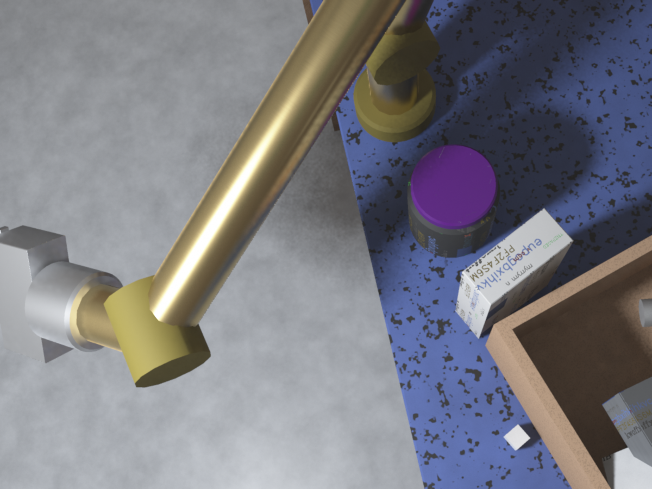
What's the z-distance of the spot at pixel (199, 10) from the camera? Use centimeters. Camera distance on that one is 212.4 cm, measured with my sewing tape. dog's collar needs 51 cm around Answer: 212.4cm
